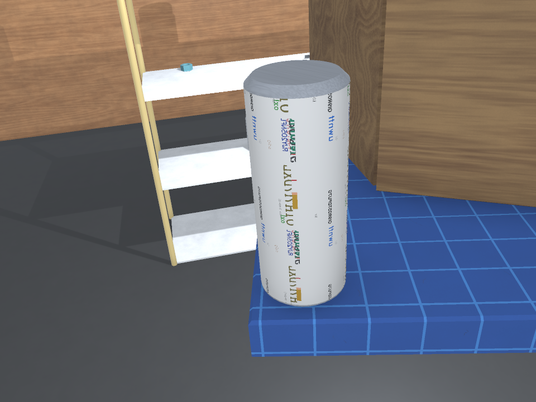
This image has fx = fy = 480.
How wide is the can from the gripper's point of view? 50 mm.
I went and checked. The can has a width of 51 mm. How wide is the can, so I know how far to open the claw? 51 mm.
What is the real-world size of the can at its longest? 140 mm.
